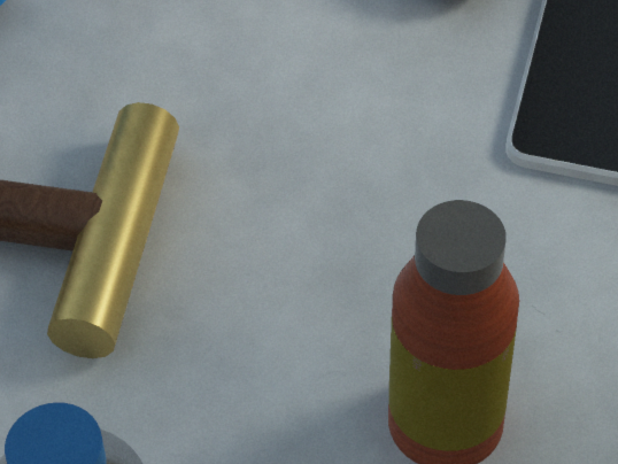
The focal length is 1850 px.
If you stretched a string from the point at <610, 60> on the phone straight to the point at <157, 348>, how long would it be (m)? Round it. 0.24 m
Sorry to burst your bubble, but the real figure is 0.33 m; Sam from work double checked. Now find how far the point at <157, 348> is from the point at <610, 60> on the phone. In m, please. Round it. 0.33 m
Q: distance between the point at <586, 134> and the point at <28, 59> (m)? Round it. 0.34 m
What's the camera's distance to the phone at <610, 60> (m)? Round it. 1.11 m
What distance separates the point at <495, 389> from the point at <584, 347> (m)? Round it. 0.11 m
